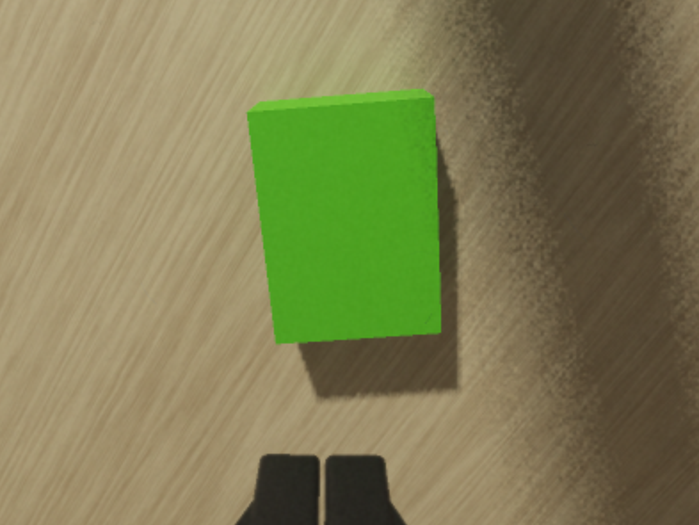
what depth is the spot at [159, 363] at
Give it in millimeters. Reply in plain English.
That's 229 mm.
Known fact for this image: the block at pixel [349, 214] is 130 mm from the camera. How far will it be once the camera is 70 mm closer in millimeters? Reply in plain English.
It works out to 60 mm.
